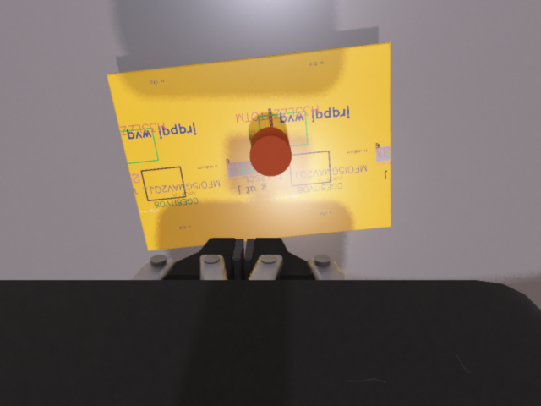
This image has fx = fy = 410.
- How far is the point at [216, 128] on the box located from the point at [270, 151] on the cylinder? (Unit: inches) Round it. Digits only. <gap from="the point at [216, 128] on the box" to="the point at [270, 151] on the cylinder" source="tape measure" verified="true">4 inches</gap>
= 4
